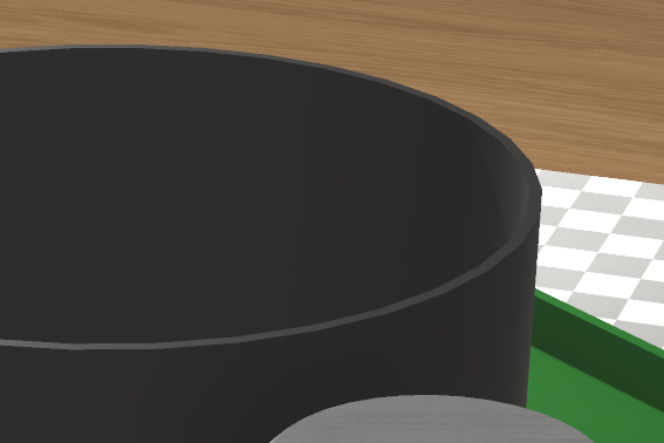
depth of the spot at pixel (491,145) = 31.6 inches.
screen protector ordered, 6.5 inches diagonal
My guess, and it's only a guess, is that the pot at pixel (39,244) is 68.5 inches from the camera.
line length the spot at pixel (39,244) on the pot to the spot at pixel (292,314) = 2.7 inches.
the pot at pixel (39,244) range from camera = 34.3 inches.
